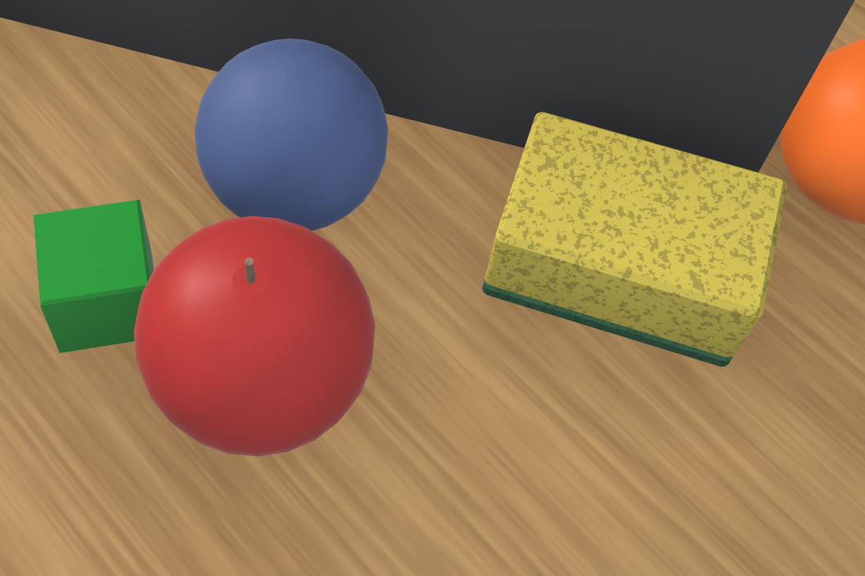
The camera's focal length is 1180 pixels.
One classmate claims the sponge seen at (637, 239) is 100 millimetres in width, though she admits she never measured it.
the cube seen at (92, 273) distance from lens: 377 millimetres
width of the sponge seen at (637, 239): 87 millimetres
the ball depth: 376 millimetres
